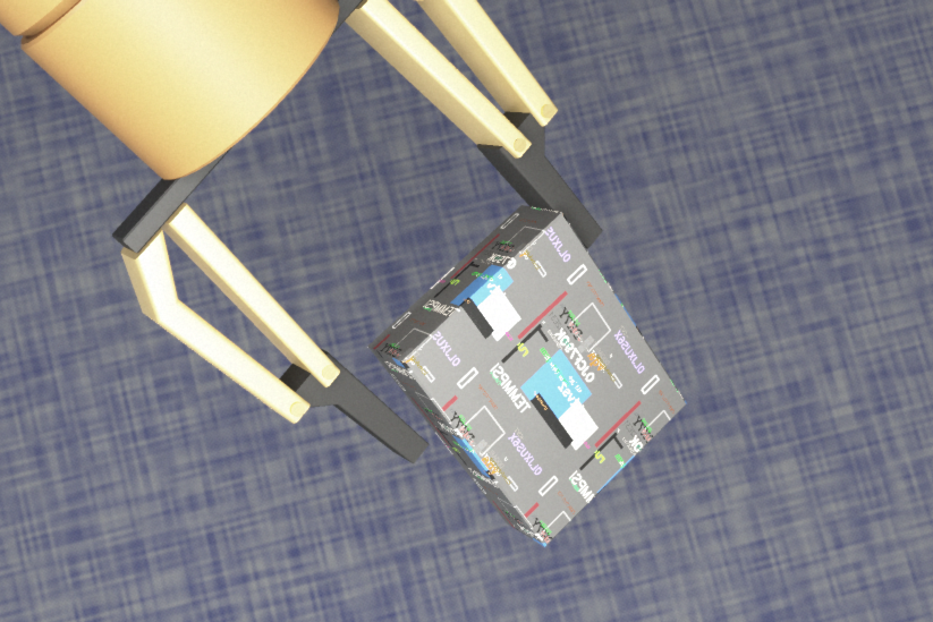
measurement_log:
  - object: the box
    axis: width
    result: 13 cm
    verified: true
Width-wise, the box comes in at 13 cm.
